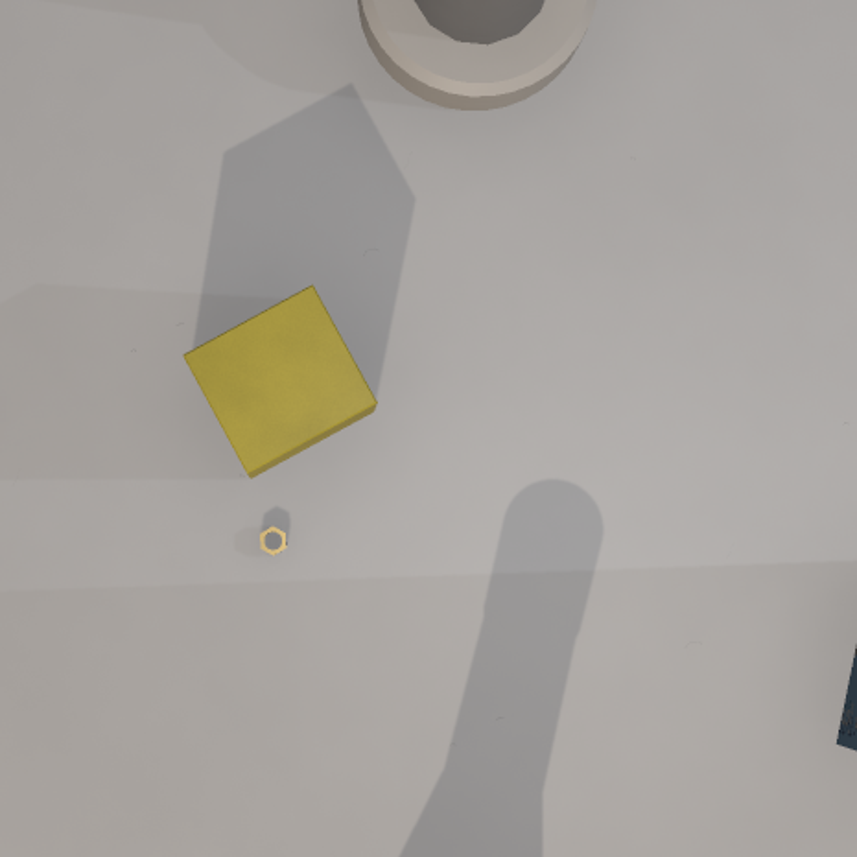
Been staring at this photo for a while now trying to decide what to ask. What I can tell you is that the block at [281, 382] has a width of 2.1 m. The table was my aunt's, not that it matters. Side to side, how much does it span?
That 2.1 m doesn't fit this picture. I'd estimate 2.1 inches.
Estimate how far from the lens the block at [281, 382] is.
32.6 inches.
